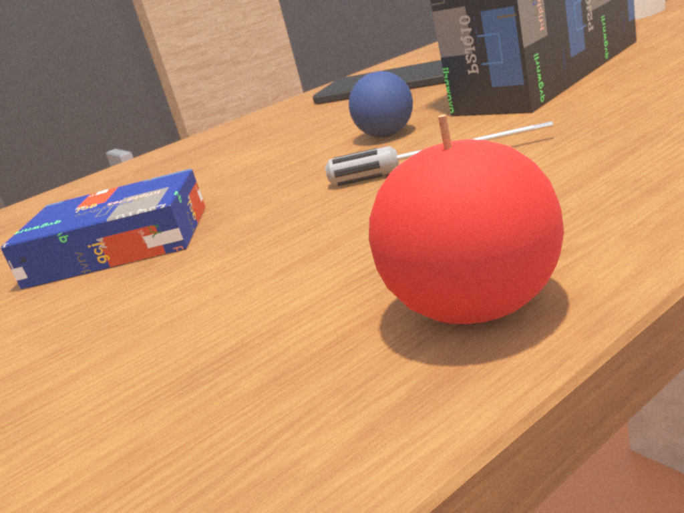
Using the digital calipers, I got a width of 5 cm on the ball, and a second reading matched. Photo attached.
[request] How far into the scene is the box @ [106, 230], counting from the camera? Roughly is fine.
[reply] The camera is 42 cm from the box @ [106, 230].
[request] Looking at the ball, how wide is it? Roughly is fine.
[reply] 5 cm wide.
